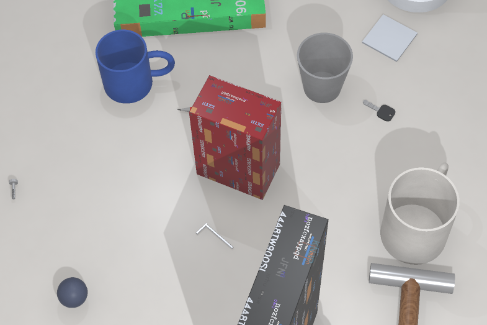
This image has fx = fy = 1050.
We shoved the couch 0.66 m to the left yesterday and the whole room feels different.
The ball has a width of 0.04 m.
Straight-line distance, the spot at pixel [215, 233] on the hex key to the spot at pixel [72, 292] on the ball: 0.21 m.
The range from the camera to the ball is 1.35 m.
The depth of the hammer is 1.35 m.
